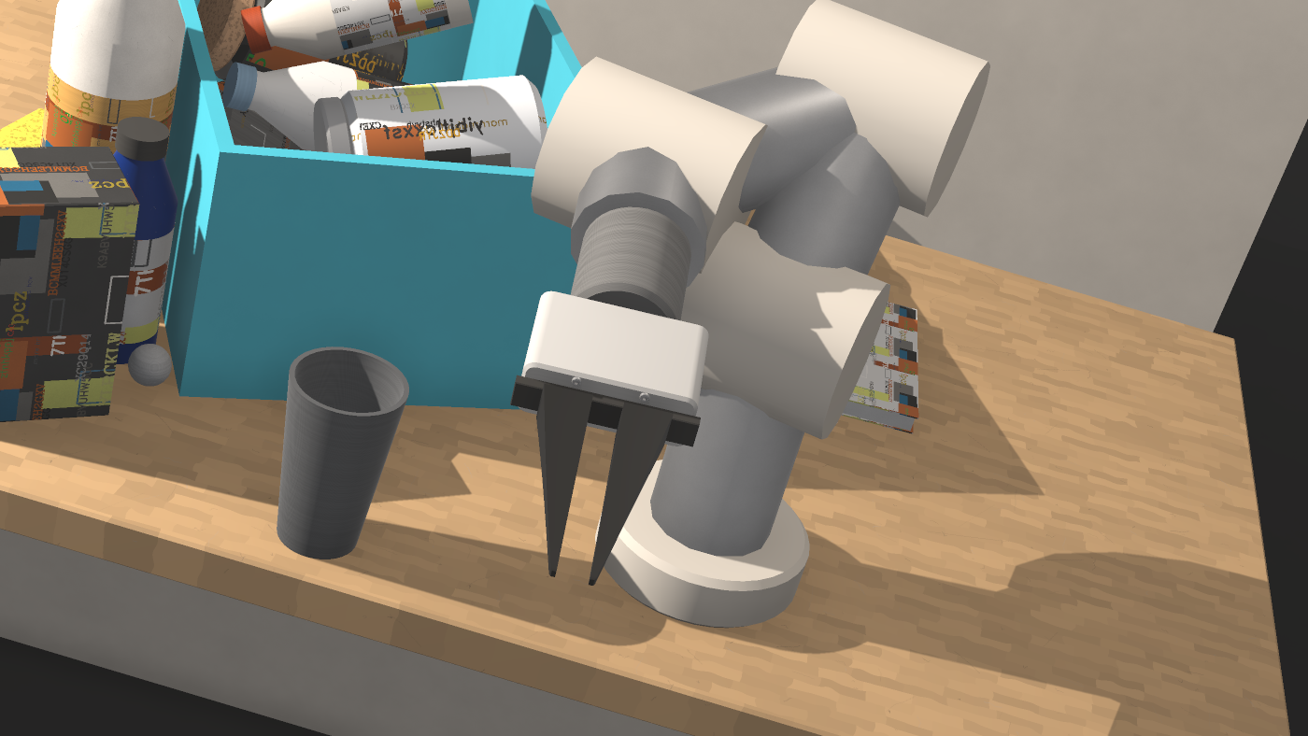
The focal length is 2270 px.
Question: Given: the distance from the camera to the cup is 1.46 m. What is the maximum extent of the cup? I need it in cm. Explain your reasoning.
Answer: Depth: about 146.0 cm (as stated)
Opposite edges: (293, 550), (359, 350)
Apparent span = sqrt((359 - 293)^2 + (550 - 350)^2) = 211 px
Actual span = depth * apparent span / focal length = 146.0 * 211 / 2270 = 13.6 cm
